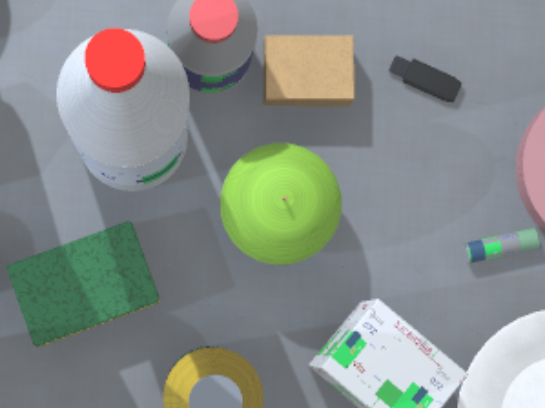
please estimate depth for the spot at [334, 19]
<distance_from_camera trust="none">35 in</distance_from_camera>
42.3 in.
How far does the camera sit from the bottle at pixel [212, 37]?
36.8 in.
